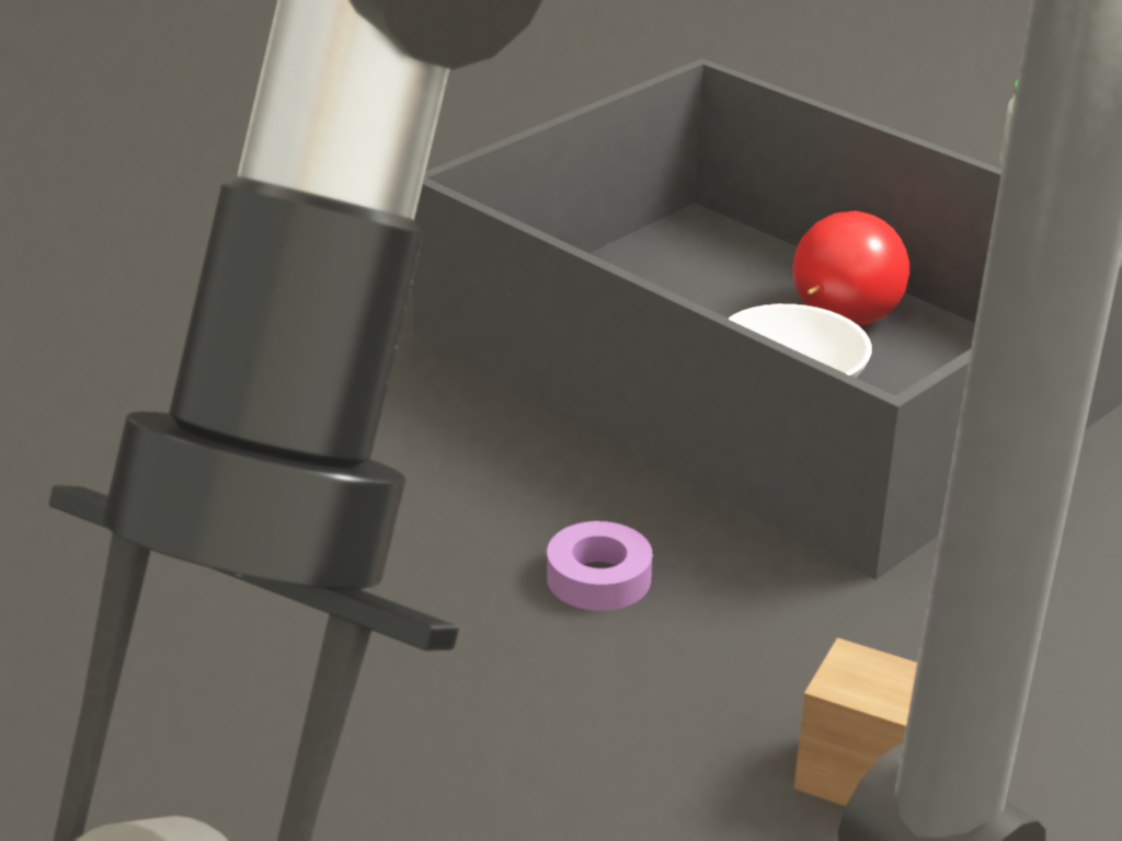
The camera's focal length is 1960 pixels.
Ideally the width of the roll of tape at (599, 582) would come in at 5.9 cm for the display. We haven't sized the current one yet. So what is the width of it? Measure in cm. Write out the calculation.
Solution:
Depth ≈ 111.9 cm
Edges: (547, 566), (651, 566)
Span in pixels = 651 - 547 = 104 px
True span = depth × span in pixels / focal length = 111.9 × 104 / 1960 = 5.9 cm
